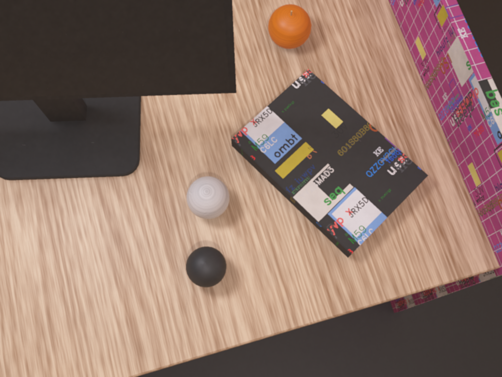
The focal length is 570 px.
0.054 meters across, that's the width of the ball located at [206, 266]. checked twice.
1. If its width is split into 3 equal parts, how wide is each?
0.018 meters
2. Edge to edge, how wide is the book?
0.169 meters
